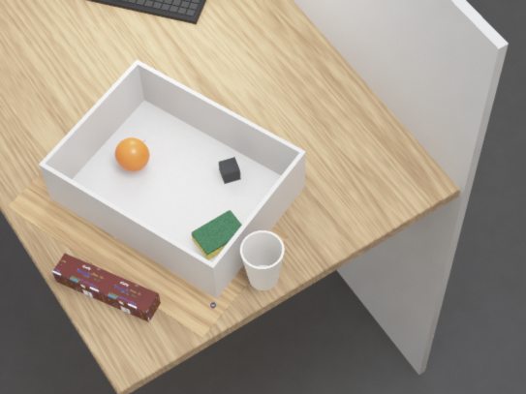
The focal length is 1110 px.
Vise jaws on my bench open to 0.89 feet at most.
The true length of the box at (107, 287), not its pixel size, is 0.7 feet.
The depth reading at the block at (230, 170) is 7.1 feet.
